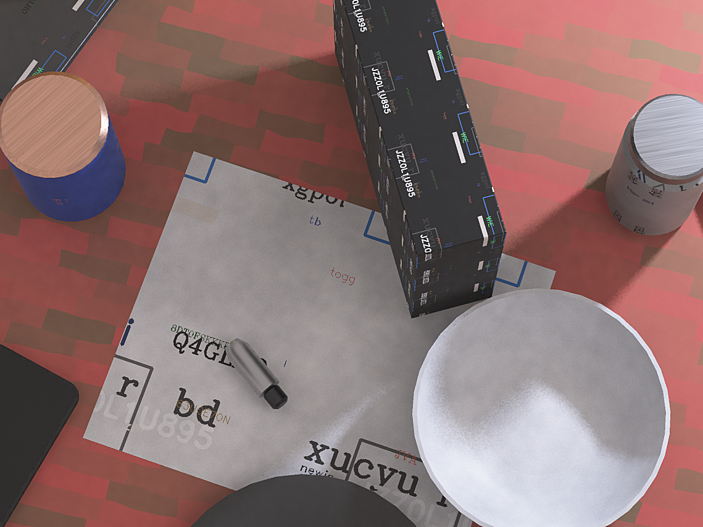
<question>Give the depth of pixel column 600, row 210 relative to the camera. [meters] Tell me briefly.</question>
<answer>Close to 1.45 metres.</answer>
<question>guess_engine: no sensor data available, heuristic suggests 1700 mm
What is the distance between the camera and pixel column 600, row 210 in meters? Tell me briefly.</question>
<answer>It's roughly 1.45 metres from the lens.</answer>
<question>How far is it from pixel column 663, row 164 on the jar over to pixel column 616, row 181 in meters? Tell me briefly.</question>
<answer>About 0.07 metres.</answer>
